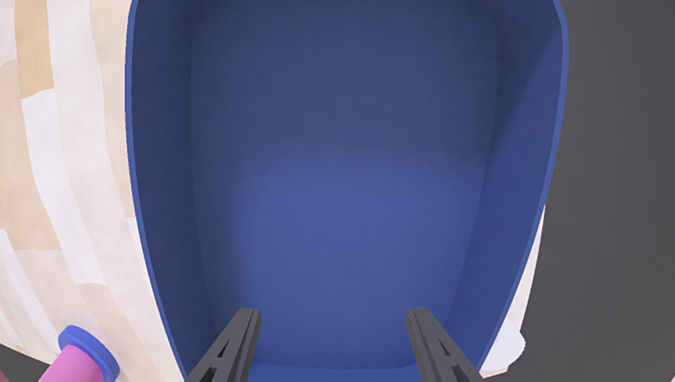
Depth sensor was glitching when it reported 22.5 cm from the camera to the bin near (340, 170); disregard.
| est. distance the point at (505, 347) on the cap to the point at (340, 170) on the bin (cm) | 20.1 |
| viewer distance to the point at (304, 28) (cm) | 16.1 |
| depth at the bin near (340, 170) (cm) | 18.9 |
